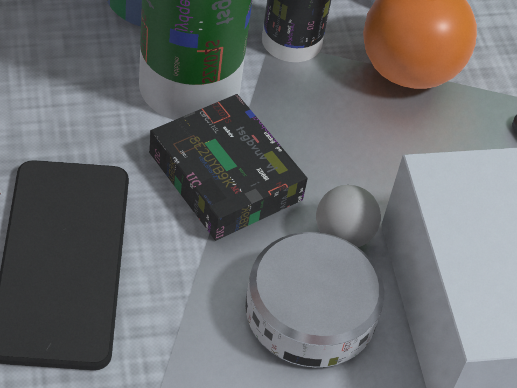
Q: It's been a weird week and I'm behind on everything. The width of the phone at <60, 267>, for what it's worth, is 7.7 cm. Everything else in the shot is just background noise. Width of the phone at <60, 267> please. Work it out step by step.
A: Actual size ≈ 7.7 cm (your figure)
So the width is 7.7 cm.
